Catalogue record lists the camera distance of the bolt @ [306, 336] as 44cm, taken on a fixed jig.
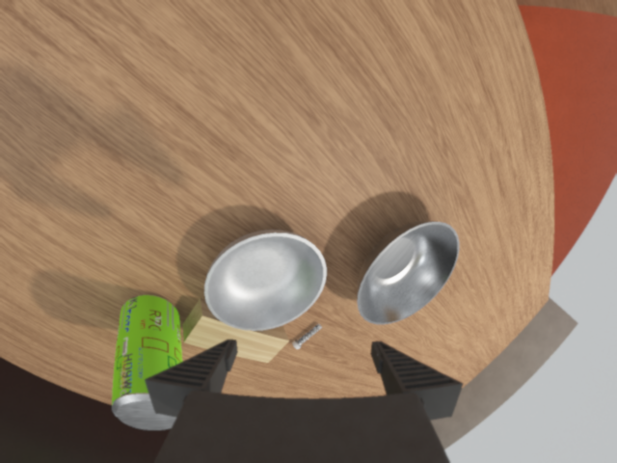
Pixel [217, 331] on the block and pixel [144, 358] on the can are 11cm apart.
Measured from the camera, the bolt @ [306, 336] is 44cm away.
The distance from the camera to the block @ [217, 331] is 34cm.
